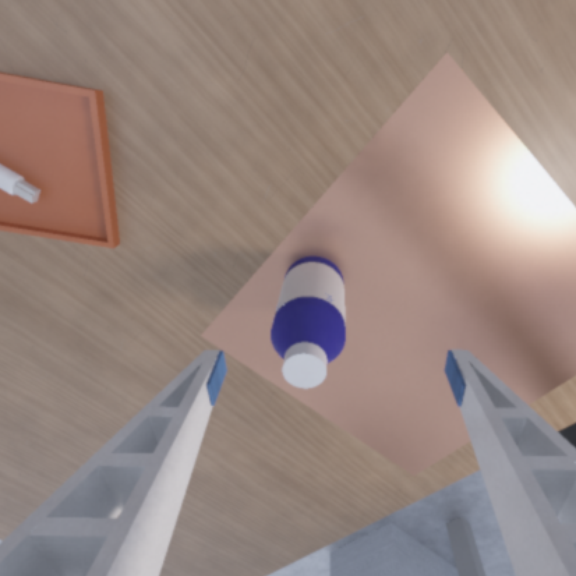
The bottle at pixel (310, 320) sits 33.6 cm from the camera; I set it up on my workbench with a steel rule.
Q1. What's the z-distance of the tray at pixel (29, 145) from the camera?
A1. About 42.2 cm

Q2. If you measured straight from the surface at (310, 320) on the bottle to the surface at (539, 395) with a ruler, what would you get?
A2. About 38.5 cm

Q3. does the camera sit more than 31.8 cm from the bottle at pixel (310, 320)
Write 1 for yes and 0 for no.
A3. 1

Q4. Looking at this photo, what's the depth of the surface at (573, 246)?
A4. About 40.2 cm

